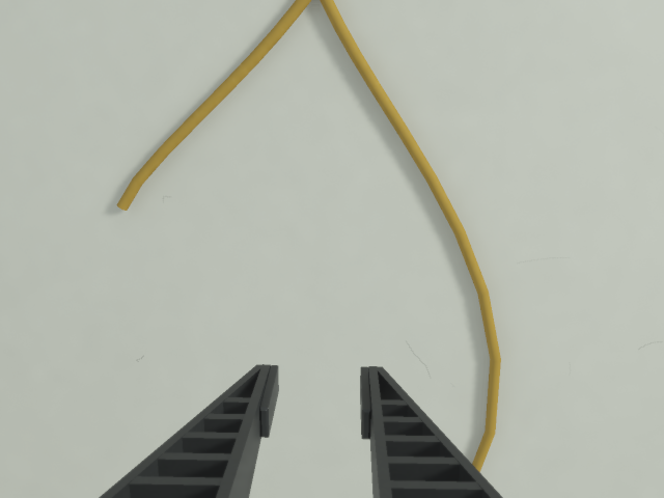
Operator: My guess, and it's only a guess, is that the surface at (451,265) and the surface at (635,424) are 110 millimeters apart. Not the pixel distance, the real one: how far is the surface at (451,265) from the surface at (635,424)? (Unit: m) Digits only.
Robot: 0.117
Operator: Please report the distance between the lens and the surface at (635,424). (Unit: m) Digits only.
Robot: 0.292
